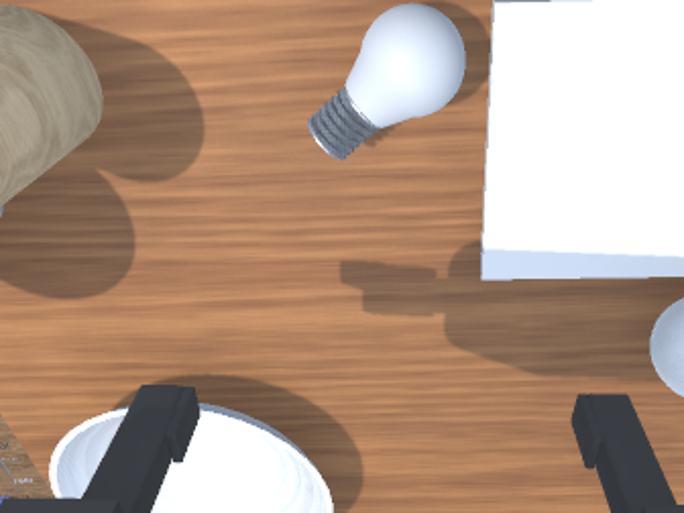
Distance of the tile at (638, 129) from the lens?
approximately 183 millimetres
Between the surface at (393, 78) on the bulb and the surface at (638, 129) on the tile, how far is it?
approximately 84 millimetres
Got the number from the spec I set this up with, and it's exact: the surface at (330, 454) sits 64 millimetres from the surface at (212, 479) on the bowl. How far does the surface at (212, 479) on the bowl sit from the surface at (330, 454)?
64 millimetres
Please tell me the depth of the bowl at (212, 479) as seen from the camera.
approximately 309 millimetres
